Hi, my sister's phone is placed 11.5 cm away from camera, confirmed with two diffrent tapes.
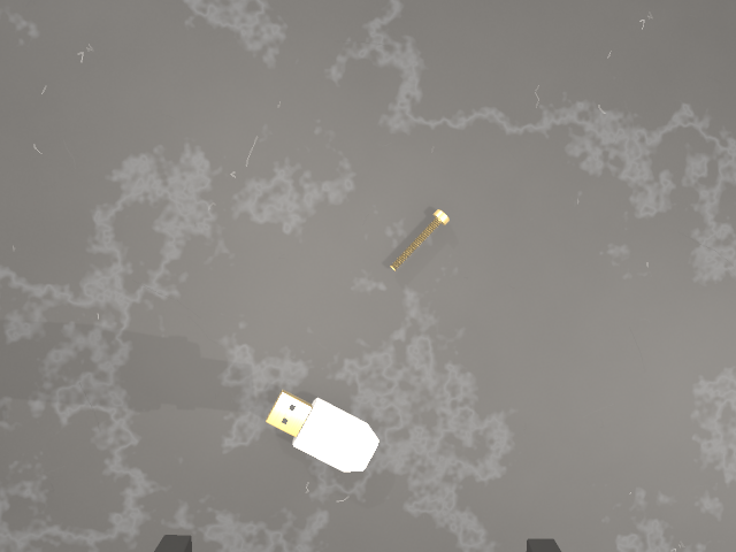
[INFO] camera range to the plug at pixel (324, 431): 25.4 cm
